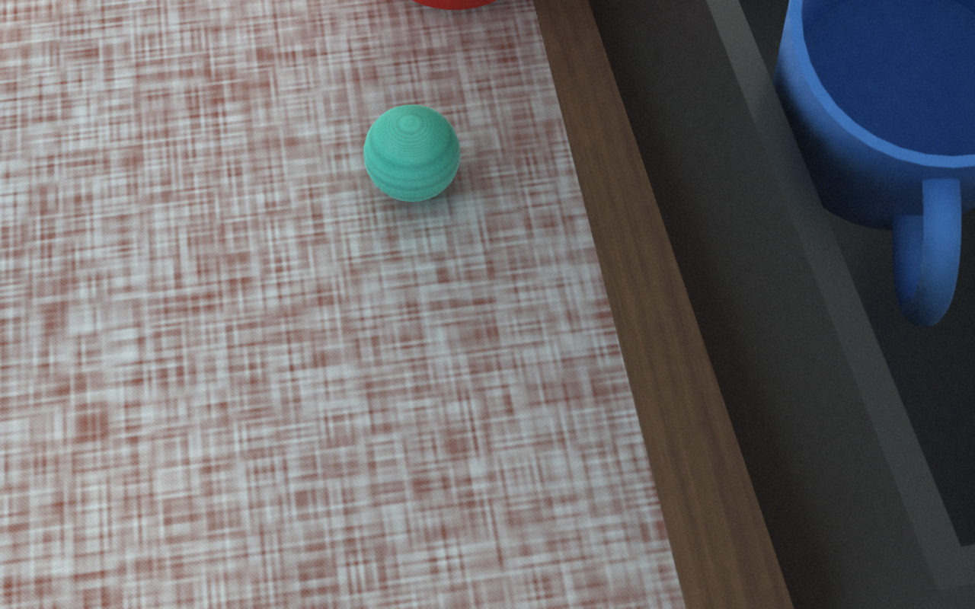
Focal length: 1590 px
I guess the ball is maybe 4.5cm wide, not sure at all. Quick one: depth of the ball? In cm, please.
54.9cm.
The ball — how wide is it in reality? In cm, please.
3.4cm.
